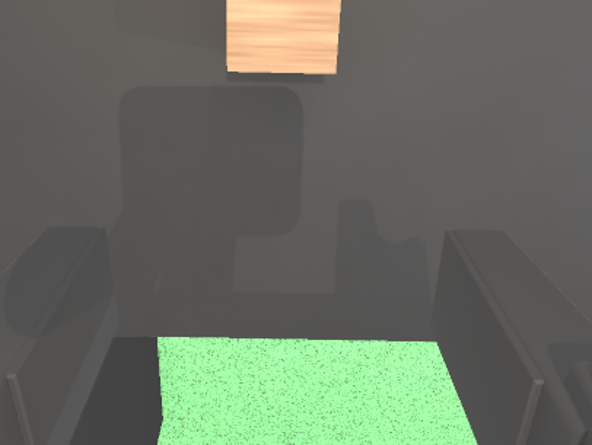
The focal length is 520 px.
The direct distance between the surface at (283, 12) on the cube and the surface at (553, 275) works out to 182mm.
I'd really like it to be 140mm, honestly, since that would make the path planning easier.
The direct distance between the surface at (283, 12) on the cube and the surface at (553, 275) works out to 182mm.
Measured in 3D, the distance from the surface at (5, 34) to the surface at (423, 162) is 179mm.
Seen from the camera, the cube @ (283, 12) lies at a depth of 164mm.
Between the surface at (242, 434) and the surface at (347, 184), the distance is 1536mm.
